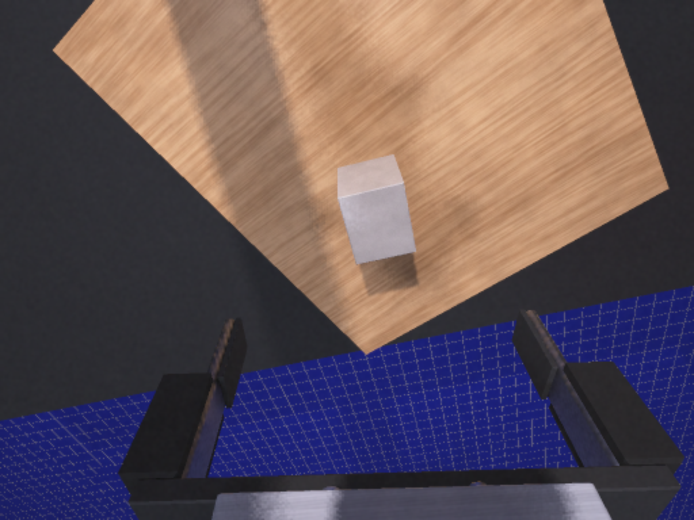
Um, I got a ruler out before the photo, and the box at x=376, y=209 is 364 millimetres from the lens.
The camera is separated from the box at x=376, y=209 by 364 millimetres.
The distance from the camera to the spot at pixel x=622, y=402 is 125 millimetres.
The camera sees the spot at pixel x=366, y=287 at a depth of 507 millimetres.
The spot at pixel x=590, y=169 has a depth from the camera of 429 millimetres.
